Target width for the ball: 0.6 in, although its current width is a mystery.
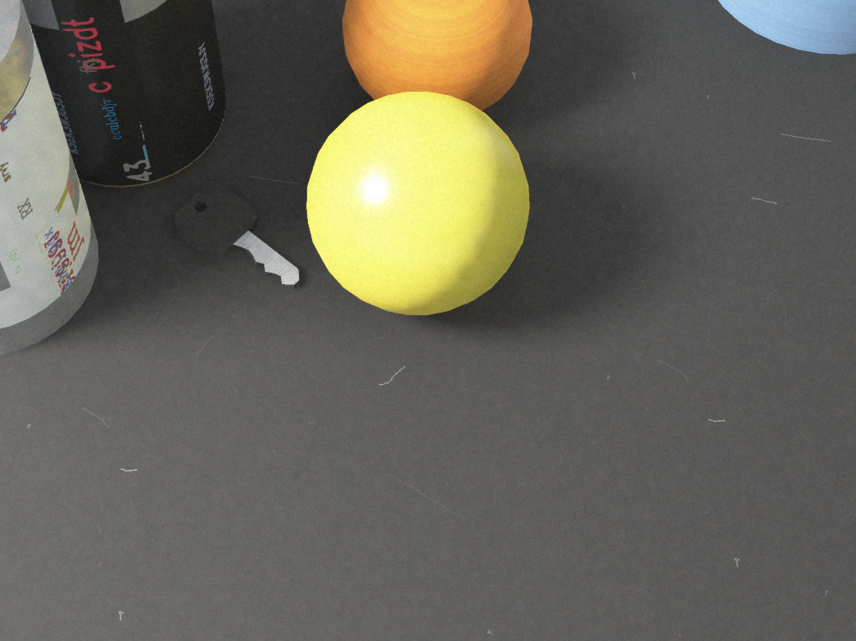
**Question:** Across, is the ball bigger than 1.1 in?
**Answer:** yes

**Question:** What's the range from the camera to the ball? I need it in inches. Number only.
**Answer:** 16.8

